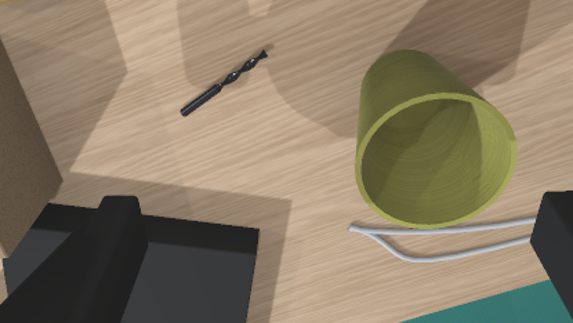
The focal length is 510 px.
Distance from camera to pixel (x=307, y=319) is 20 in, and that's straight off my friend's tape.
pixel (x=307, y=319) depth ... 20 in.
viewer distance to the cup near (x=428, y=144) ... 14.3 in.
